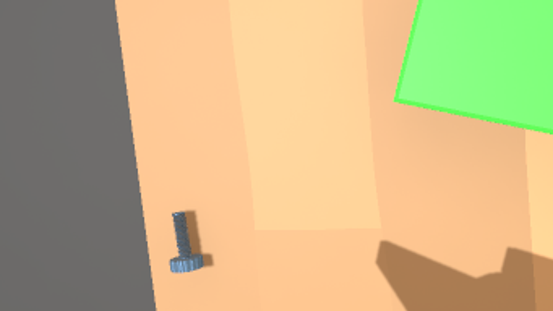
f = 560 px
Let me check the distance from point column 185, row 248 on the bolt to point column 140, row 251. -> 3 centimetres.
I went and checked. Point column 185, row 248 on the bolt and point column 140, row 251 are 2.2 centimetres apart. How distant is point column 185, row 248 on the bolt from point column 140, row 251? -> 2.2 centimetres.
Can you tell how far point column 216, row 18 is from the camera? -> 17.2 centimetres.
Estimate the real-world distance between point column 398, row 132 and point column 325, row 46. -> 3.2 centimetres.
